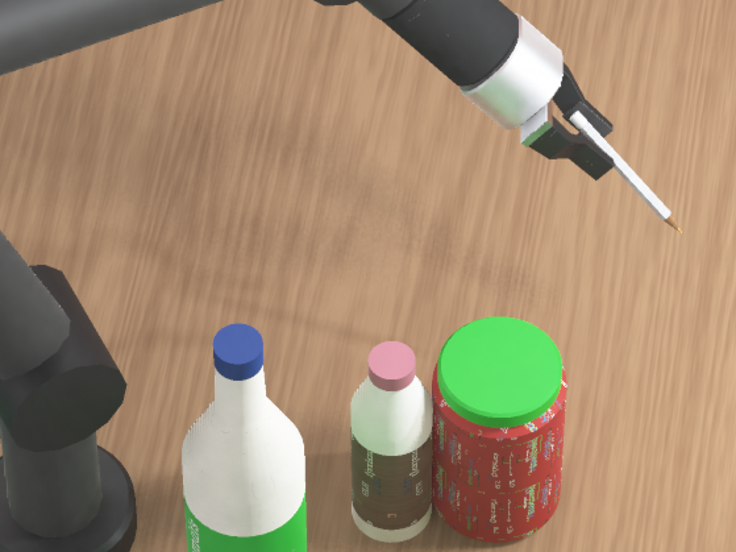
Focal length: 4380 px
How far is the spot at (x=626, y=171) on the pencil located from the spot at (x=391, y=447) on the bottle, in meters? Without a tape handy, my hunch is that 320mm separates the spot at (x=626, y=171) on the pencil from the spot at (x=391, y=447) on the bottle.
~0.25 m.
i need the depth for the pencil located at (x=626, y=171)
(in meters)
~2.87 m.
